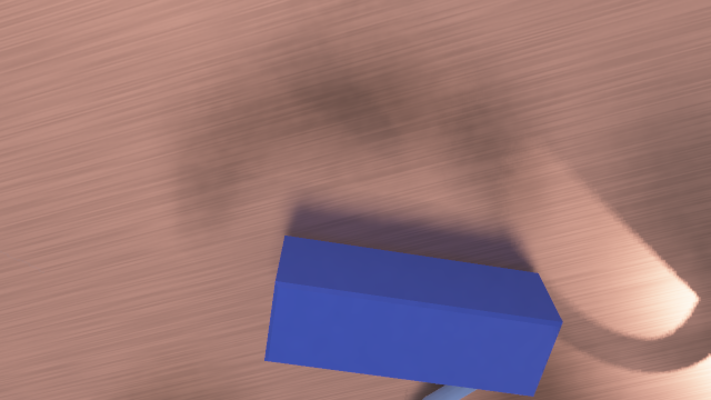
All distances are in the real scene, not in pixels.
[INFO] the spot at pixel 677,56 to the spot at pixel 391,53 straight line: 6.7 cm.
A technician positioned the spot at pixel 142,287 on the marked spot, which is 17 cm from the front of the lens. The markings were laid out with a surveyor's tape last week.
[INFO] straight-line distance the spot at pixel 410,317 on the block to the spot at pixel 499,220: 3.7 cm.
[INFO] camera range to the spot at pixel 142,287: 17 cm.
